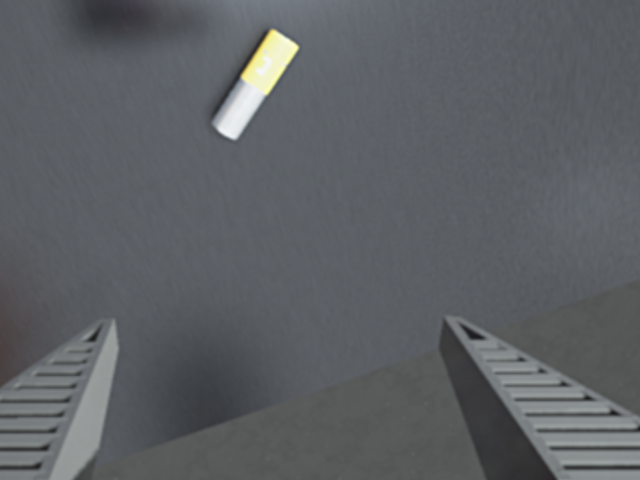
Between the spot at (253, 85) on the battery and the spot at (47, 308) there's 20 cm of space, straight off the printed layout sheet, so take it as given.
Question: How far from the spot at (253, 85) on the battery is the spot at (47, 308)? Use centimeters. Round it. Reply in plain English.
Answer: 20 cm, going by the figure you gave.

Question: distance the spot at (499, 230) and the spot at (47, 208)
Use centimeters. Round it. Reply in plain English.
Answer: I get 31 cm.

